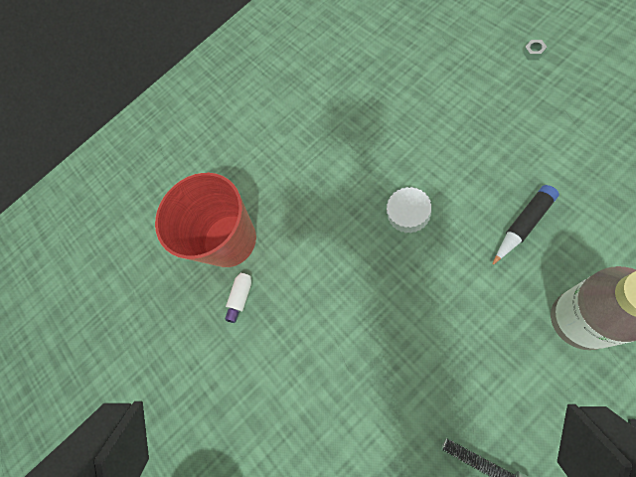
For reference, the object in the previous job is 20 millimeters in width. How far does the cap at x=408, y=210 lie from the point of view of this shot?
Looks like 426 millimeters.
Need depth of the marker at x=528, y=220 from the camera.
Estimated at 397 millimeters.
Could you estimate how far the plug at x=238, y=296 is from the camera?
Approximately 431 millimeters.
